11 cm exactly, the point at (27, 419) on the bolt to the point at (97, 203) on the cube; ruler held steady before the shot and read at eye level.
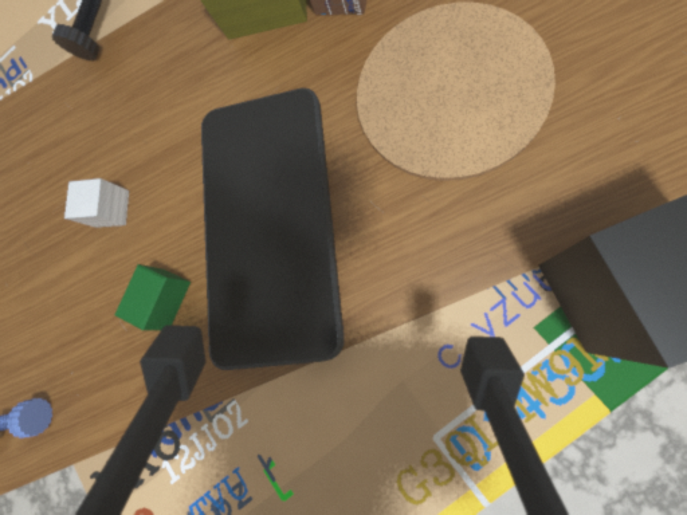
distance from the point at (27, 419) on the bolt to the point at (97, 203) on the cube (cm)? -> 11
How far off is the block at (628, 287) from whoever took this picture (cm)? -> 10.2
